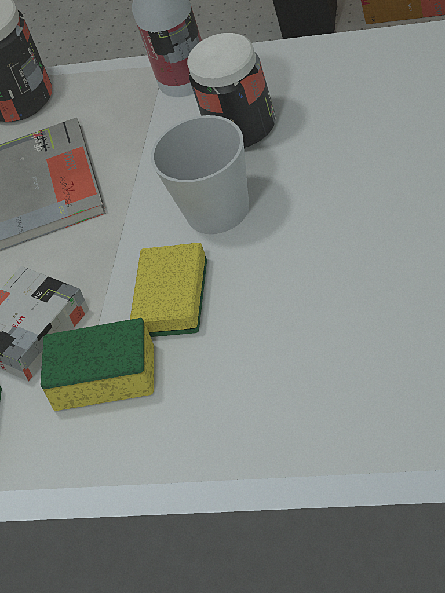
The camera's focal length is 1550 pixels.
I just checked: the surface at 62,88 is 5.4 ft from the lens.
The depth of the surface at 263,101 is 4.9 ft.
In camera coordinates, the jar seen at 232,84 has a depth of 4.8 ft.
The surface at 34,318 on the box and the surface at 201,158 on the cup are 0.7 ft apart.
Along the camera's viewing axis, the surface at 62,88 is 5.4 ft out.
